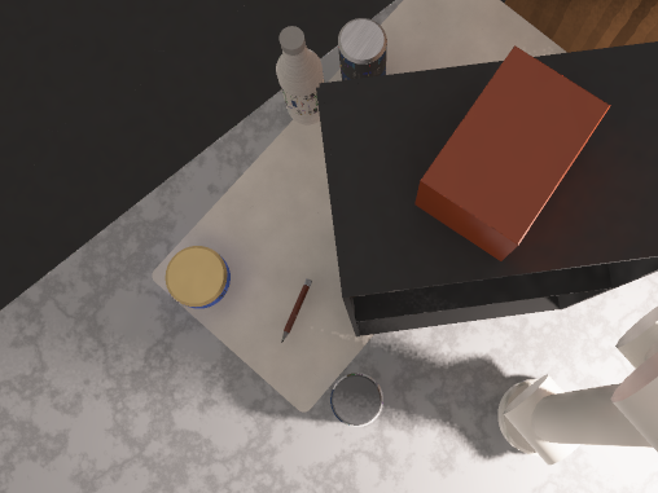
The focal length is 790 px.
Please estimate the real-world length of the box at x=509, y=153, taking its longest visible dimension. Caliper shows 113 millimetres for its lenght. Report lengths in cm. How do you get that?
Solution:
Physical span ≈ 11.3 cm, as given
So the length is 11.3 cm.
